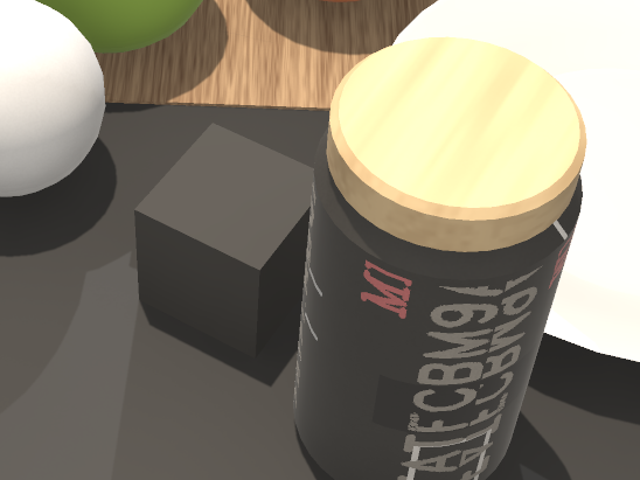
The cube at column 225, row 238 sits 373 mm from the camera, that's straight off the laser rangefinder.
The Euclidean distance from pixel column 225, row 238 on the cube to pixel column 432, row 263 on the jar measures 93 mm.
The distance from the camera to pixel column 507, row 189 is 286 mm.
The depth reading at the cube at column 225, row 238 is 373 mm.
